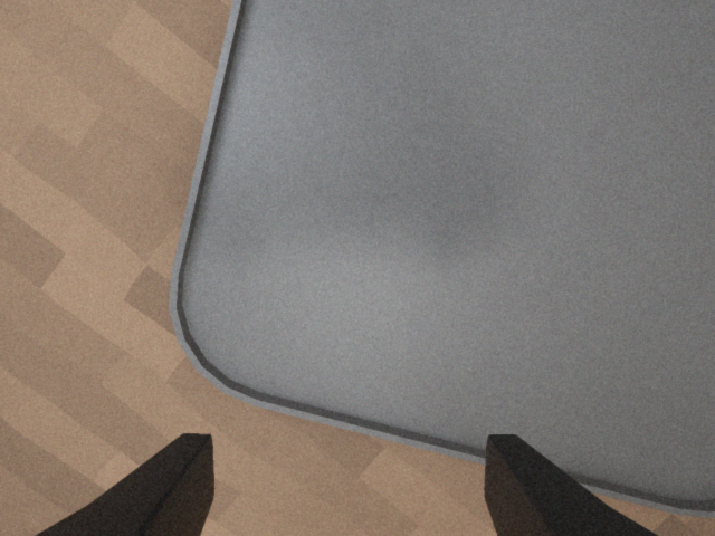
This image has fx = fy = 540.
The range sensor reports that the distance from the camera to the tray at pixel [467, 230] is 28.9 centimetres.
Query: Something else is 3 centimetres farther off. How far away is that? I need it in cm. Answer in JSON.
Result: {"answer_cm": 31.9}
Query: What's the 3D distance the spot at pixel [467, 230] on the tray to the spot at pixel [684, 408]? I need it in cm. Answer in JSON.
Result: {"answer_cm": 16.6}
